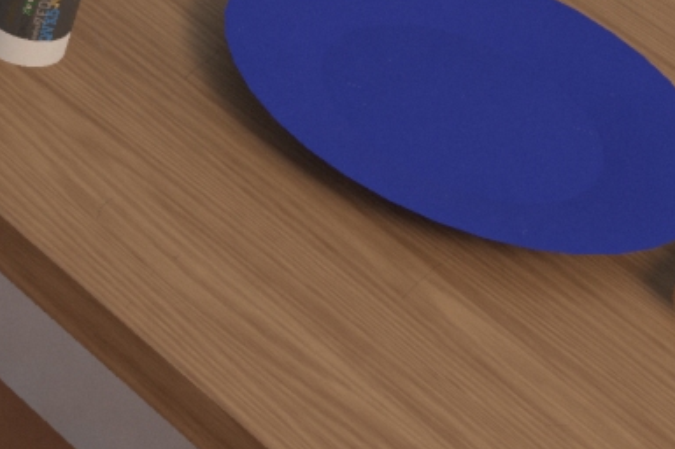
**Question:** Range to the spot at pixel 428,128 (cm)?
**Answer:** about 102 centimetres

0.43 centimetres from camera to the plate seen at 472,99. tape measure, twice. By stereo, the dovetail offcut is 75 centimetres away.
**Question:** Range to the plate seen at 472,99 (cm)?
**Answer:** About 106 centimetres, going by the photo. Is 0.43 centimetres a typo?

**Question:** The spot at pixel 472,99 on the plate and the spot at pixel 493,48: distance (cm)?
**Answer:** about 6 centimetres

